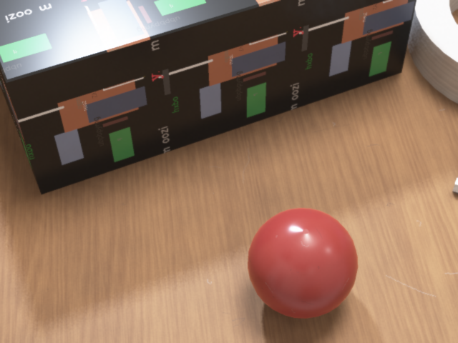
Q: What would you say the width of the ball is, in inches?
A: 1.6 inches.
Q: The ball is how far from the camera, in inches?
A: 11.9 inches.
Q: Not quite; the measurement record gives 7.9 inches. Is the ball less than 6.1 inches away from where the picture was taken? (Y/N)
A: N.
